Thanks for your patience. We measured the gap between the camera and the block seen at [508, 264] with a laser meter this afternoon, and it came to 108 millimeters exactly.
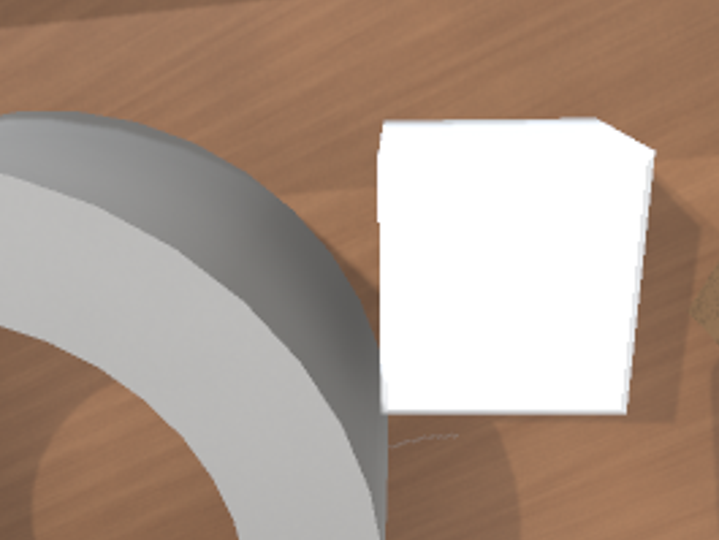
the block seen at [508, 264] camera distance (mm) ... 108
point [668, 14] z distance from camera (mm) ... 133
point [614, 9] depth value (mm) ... 133
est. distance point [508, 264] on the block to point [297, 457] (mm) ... 36
